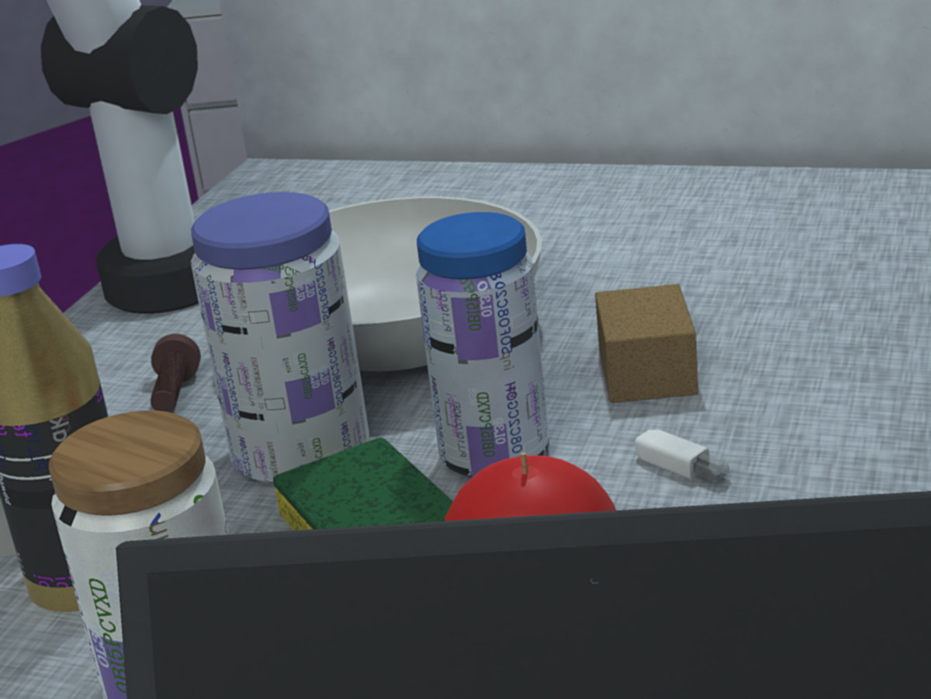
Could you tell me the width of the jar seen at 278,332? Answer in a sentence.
The width of the jar seen at 278,332 is 3.1 in.

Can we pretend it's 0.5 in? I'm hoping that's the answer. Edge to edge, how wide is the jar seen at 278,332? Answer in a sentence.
For the jar seen at 278,332, the width is 3.1 in.

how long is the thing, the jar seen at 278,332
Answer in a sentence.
The span of the jar seen at 278,332 along its longest direction is 5.9 in.

